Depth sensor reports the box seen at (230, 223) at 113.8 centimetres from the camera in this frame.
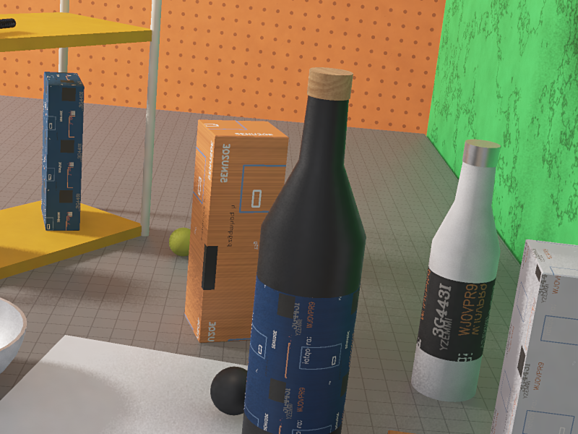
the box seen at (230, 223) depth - 113.8 centimetres
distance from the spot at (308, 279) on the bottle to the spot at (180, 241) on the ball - 62.7 centimetres
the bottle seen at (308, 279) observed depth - 83.7 centimetres
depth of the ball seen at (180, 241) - 143.7 centimetres
